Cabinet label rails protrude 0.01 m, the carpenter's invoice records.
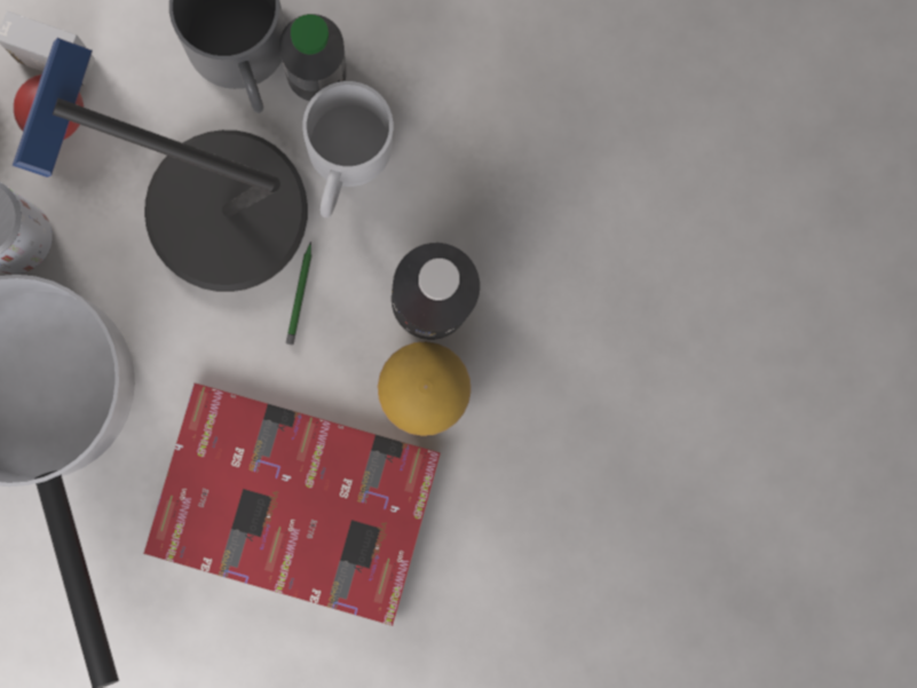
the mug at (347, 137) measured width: 0.07 m
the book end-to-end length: 0.22 m
